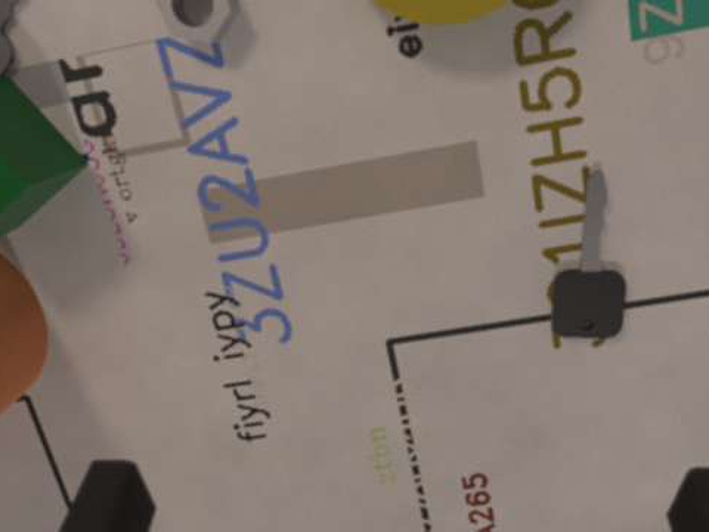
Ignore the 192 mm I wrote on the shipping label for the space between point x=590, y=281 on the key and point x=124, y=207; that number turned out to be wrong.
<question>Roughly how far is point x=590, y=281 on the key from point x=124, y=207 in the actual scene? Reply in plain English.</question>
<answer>Roughly 154 mm.</answer>
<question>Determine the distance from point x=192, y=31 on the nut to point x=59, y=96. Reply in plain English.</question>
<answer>roughly 53 mm</answer>
